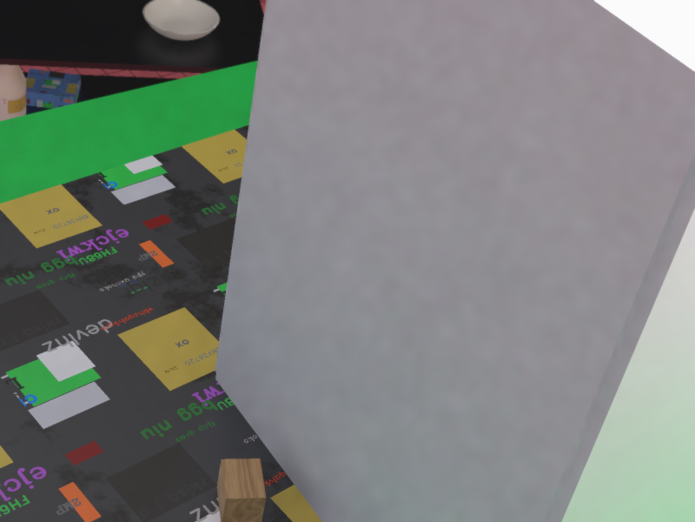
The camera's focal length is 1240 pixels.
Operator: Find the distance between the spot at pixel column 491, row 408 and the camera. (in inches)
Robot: roughly 23.6 inches
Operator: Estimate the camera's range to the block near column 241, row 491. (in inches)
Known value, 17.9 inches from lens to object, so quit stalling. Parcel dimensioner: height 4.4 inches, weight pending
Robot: 17.9 inches
